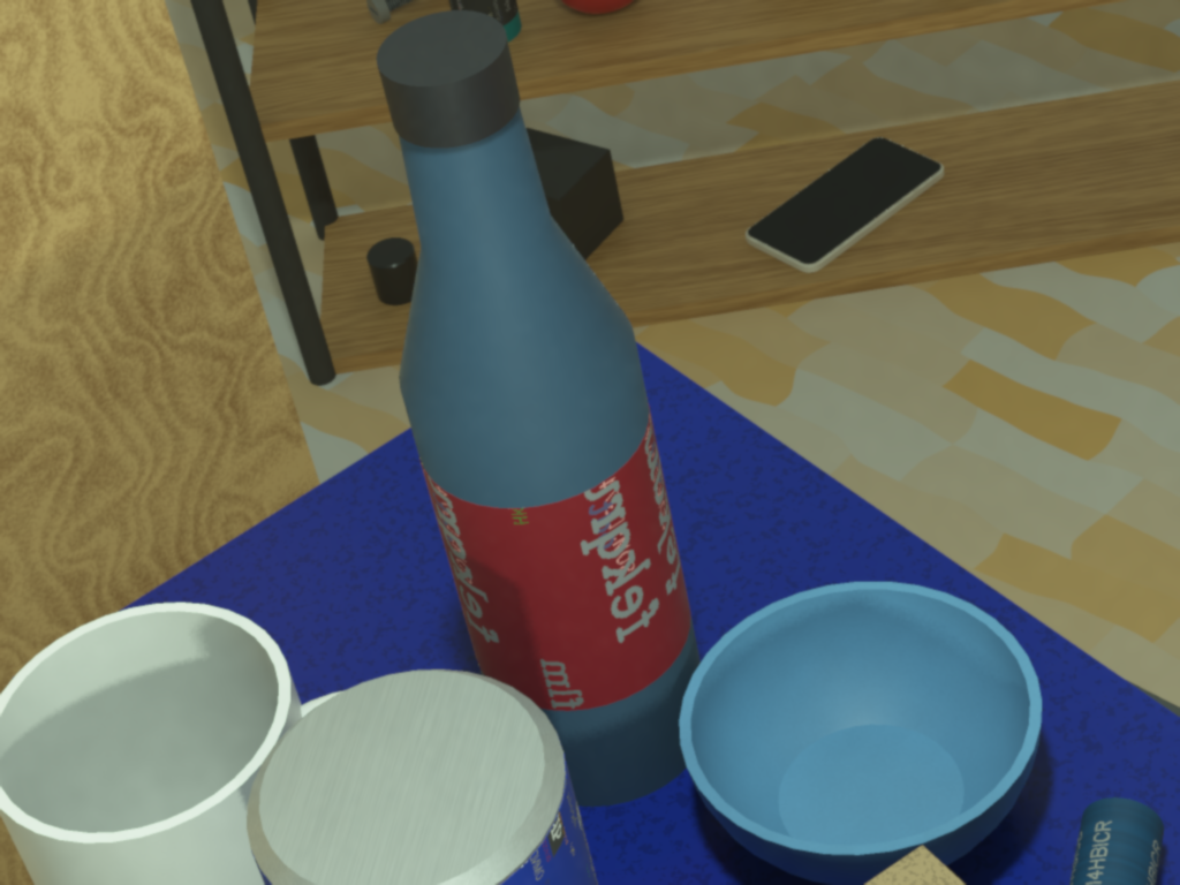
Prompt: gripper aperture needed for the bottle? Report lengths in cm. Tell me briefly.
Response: Approximately 5.8 cm.

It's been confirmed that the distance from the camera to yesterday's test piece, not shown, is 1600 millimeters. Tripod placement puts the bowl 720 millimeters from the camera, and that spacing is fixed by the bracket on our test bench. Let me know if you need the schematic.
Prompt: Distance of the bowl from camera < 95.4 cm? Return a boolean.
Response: True

